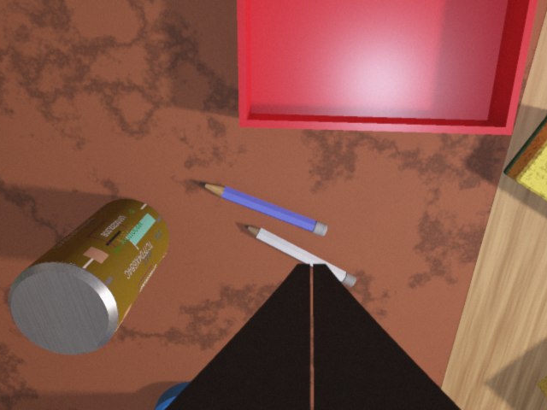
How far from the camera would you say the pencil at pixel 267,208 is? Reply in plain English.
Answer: The camera depth at the pencil at pixel 267,208 is 14.2 inches.
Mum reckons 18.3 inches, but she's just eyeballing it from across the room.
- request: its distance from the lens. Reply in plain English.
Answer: The camera sees the pencil at pixel 267,208 at a depth of 14.2 inches.
